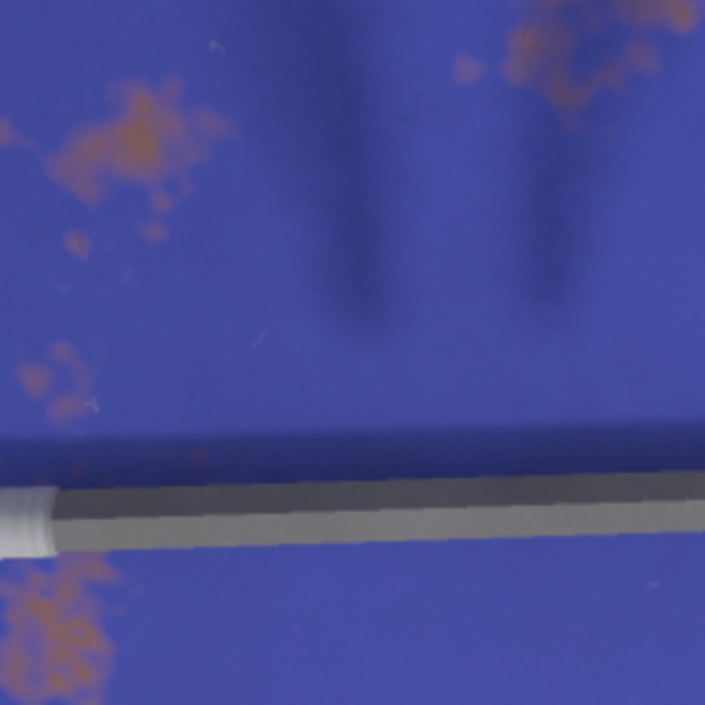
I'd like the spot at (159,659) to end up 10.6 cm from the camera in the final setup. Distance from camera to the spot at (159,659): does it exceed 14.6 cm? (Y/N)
Y
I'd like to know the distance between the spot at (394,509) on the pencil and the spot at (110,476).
4.2 cm
